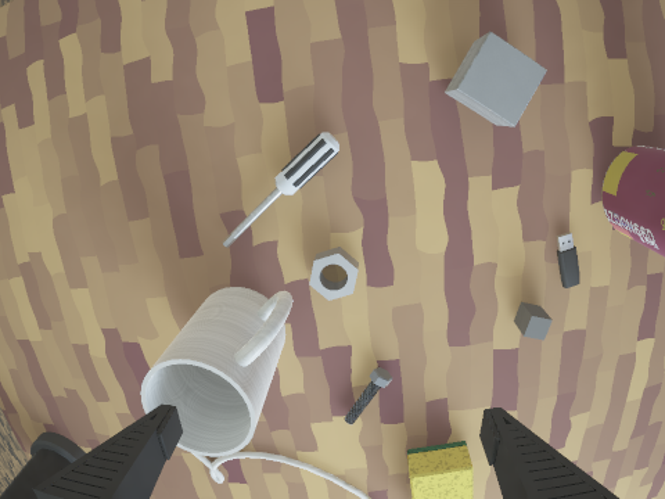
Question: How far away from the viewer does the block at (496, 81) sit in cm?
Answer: 24.3 cm

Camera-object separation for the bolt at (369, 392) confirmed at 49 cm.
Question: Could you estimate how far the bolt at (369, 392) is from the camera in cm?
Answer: 49 cm

